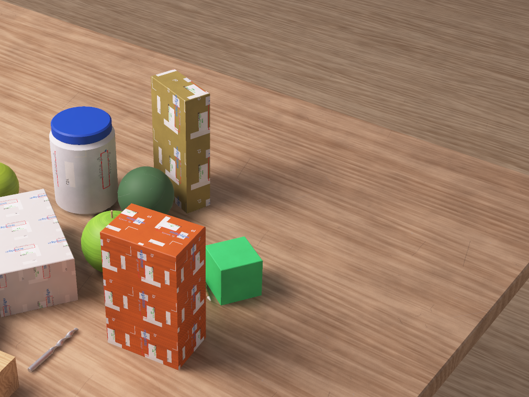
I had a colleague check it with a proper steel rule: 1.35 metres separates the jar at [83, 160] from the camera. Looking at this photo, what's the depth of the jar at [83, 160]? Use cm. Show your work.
Depth ≈ 135.0 cm (as stated)
No estimate is needed, so the answer is 135.0 cm.
